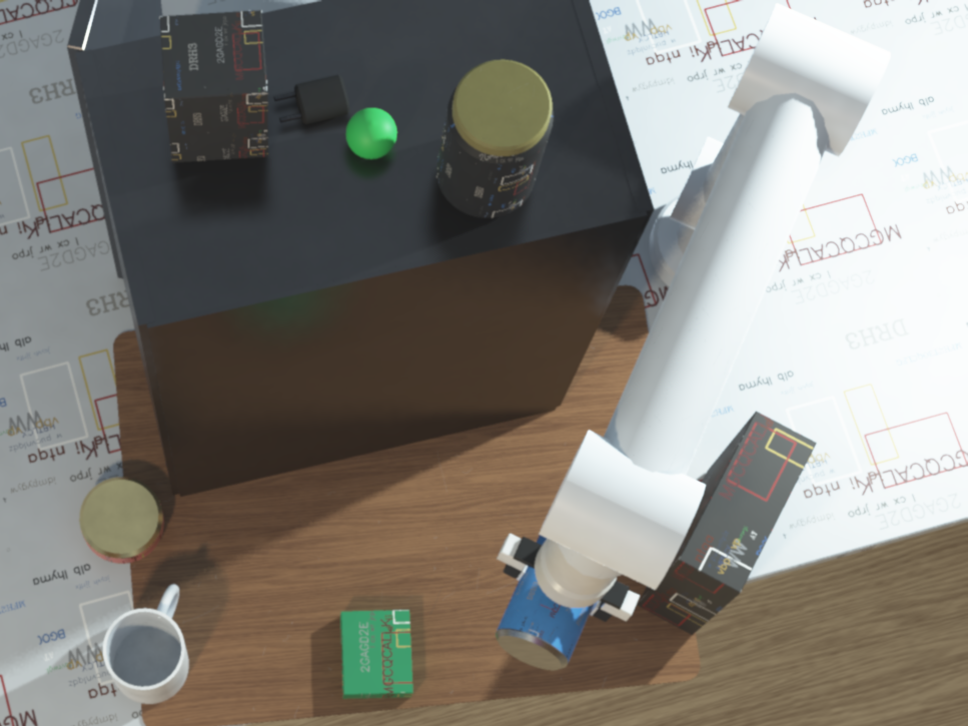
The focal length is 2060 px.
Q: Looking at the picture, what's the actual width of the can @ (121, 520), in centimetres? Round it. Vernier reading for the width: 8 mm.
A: That 8 mm doesn't fit this picture. I'd estimate 8 cm.
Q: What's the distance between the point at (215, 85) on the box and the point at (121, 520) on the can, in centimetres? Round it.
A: 68 cm
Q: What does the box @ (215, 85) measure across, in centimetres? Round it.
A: 8 cm
